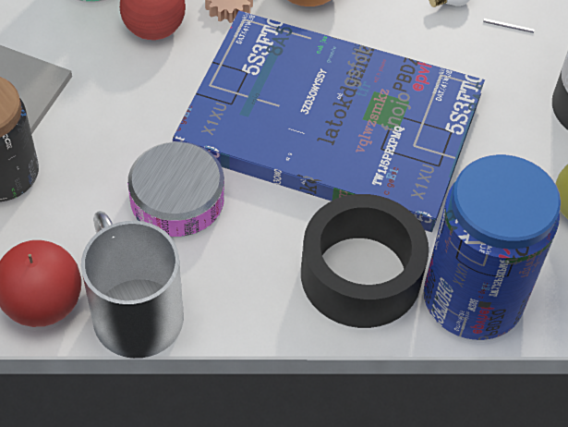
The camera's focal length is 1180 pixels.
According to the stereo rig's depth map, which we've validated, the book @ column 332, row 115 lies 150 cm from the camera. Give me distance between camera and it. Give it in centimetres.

150 cm

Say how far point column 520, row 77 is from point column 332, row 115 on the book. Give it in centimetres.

about 27.2 cm

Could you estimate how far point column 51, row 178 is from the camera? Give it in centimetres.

about 146.7 cm

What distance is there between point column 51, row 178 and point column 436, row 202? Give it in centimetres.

about 47.8 cm

